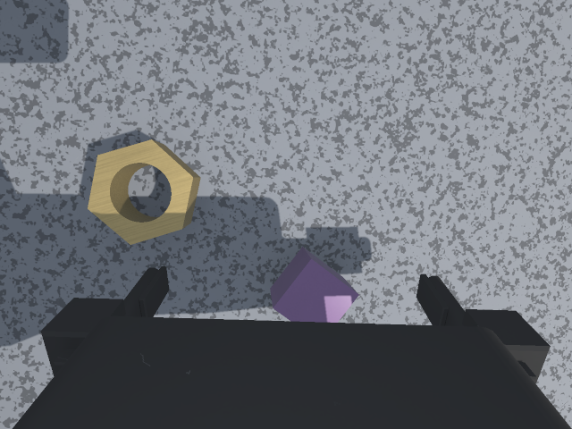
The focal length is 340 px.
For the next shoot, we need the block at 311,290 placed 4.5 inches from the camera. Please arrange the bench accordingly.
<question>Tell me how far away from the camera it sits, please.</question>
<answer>~5.7 inches.</answer>
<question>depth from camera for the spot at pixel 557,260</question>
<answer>~7.2 inches.</answer>
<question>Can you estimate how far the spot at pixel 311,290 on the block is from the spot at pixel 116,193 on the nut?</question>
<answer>~3.7 inches.</answer>
